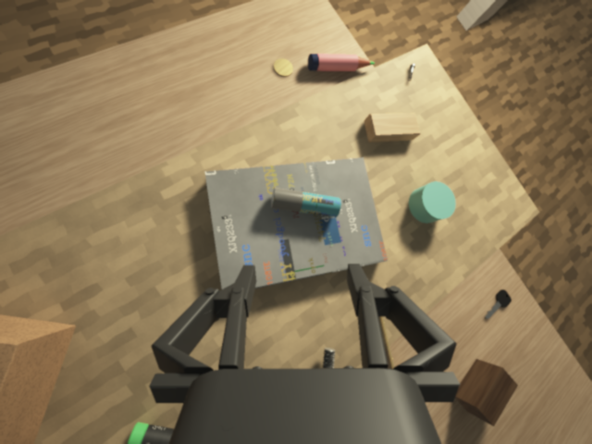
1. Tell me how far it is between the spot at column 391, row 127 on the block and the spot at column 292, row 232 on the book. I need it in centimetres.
about 18.8 centimeters
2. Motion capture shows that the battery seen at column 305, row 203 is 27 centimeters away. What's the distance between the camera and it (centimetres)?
27 centimeters
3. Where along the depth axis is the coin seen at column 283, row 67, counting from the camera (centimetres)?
about 33.8 centimeters
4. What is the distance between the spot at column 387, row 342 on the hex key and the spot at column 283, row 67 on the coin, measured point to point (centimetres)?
about 34.5 centimeters
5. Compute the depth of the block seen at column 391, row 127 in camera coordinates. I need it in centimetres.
about 33.9 centimeters
